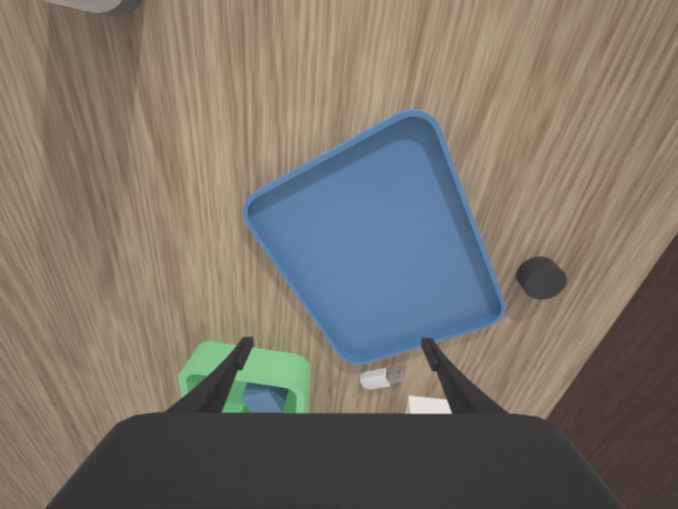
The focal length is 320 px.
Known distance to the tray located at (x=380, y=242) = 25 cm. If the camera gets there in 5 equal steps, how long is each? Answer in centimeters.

5 cm

